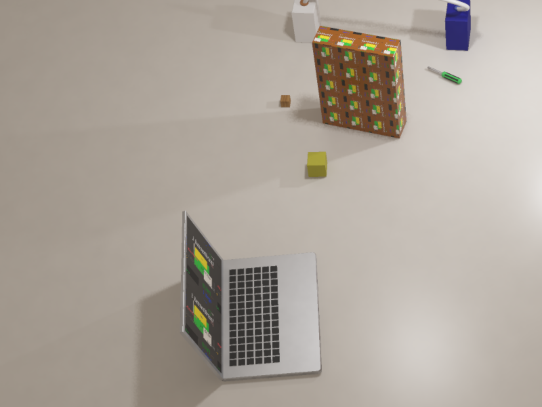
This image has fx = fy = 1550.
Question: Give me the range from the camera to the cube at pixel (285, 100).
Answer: 3.86 m

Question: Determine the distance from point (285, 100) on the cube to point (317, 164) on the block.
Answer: 0.25 m

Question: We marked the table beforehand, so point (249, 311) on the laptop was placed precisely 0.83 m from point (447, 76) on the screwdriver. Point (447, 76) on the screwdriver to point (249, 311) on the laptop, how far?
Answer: 0.83 m

